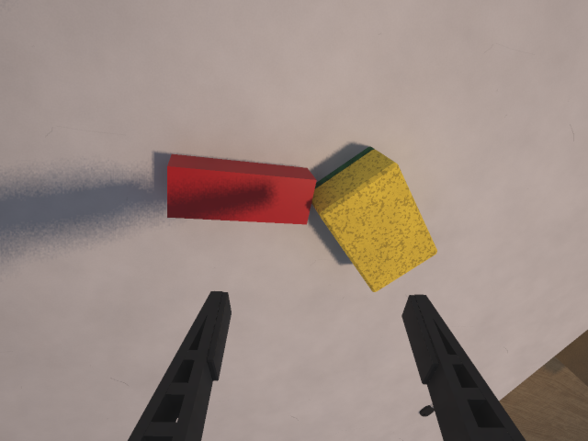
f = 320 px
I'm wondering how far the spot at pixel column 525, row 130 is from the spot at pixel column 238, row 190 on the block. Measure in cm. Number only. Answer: 22.7
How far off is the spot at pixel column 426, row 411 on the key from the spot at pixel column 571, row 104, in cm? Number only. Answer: 38.6
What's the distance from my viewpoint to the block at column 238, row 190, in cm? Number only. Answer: 19.5
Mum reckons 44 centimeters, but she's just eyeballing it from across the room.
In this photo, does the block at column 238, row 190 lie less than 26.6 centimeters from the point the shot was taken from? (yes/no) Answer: Yes
